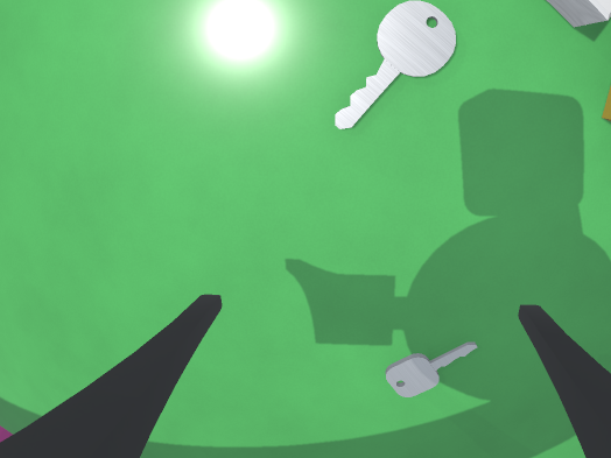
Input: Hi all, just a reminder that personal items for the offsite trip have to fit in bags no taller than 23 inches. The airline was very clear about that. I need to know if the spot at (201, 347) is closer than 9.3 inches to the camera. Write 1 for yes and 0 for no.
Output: 1
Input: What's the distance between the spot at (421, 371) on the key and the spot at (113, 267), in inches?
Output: 5.7 inches.
